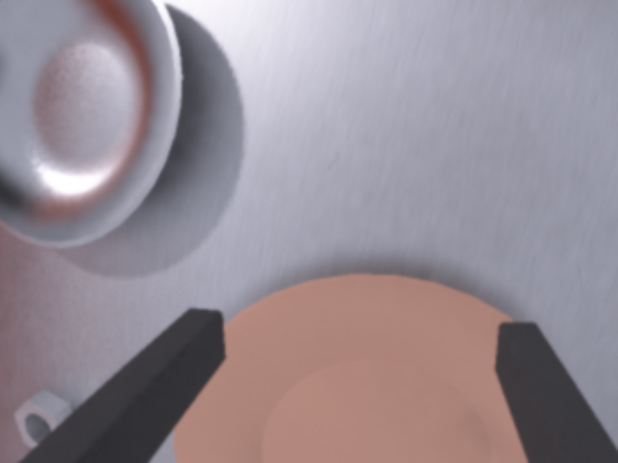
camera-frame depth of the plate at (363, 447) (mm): 255
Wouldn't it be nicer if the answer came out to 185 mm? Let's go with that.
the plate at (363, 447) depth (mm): 255
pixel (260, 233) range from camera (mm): 253
